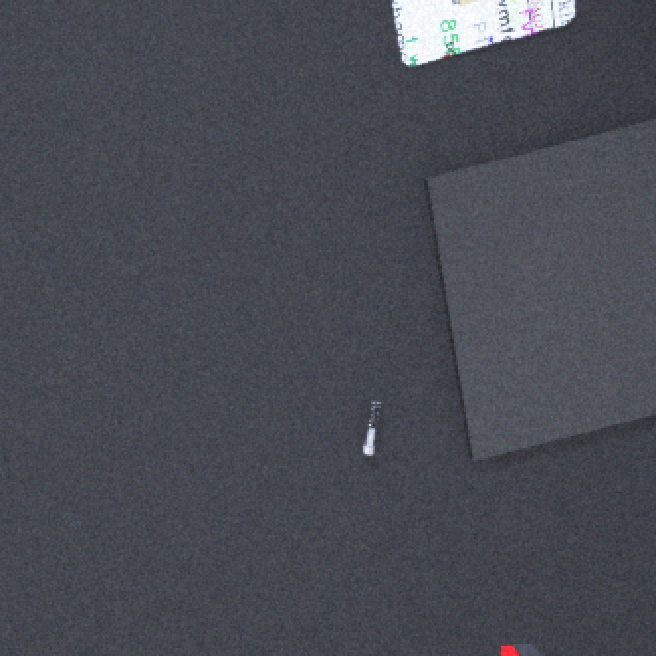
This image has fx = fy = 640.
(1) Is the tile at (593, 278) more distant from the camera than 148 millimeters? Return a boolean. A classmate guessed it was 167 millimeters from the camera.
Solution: True.
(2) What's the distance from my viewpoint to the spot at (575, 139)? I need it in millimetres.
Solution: 222
